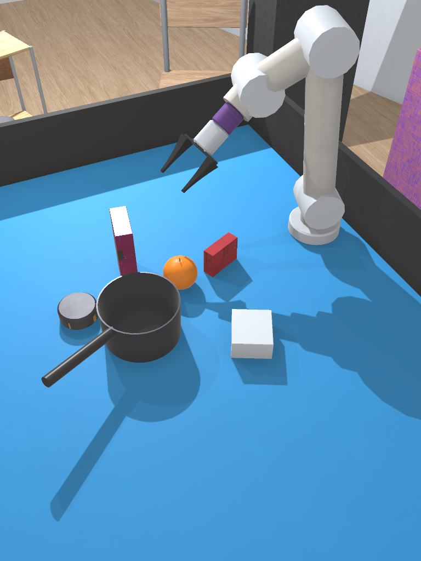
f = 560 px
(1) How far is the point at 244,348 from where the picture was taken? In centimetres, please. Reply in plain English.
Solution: The point at 244,348 sits 112 cm from the camera.
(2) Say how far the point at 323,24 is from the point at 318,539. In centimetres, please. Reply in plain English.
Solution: Taking depth into account, the point at 323,24 and the point at 318,539 are 89.8 cm apart.
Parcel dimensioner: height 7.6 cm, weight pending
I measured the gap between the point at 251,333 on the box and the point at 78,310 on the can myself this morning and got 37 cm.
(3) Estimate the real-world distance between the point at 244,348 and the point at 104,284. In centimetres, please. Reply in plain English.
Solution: A string stretched from the point at 244,348 to the point at 104,284 would measure 37.5 cm.
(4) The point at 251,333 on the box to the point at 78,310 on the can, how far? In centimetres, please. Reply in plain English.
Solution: The Euclidean distance from the point at 251,333 on the box to the point at 78,310 on the can measures 37 cm.
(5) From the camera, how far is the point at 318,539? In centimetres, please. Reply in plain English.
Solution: The distance from the camera to the point at 318,539 is 88.8 cm.
